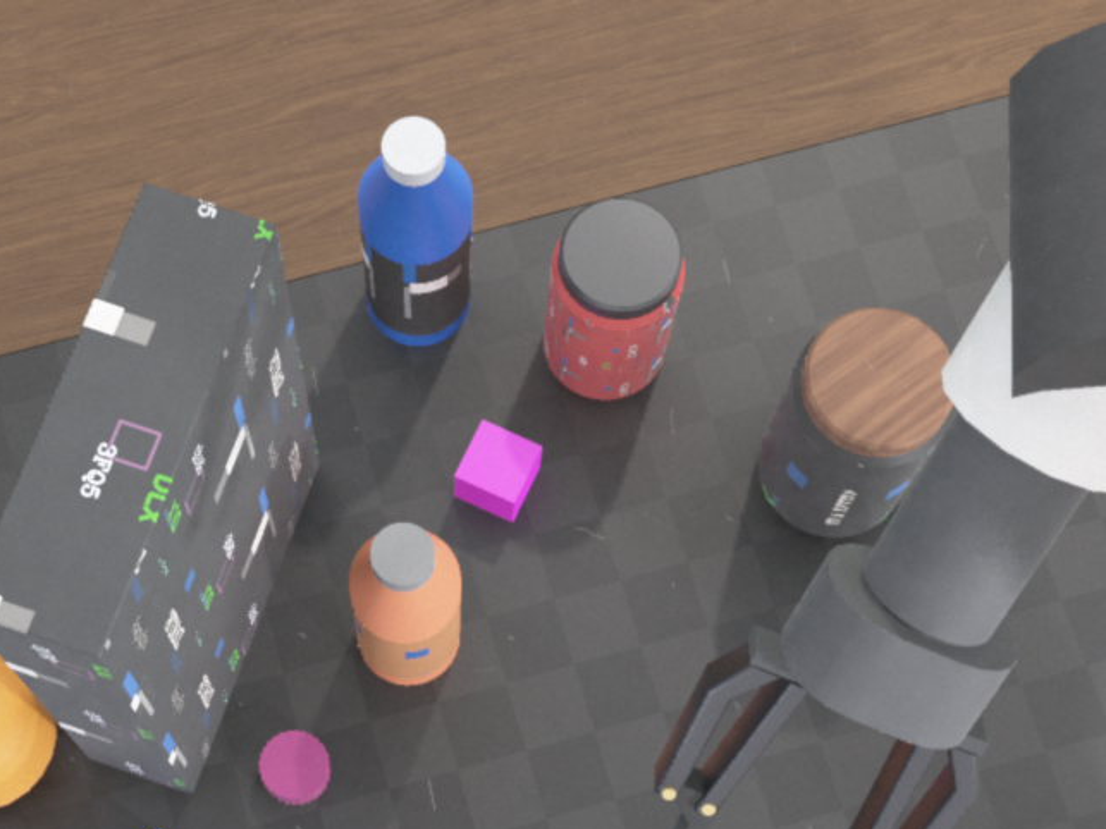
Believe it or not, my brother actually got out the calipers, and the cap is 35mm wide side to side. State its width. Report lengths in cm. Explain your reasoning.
Actual size ≈ 3.5 cm (as stated)
Answer: 3.5 cm
